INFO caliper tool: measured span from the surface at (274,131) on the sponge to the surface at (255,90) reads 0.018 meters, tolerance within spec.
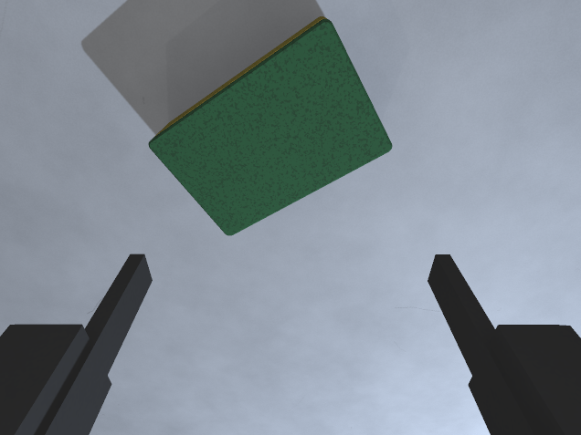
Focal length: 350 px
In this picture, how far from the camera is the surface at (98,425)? 0.331 meters
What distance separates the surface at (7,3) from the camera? 0.147 meters
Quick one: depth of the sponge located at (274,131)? 0.145 meters
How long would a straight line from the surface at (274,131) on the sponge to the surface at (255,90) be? 0.018 meters
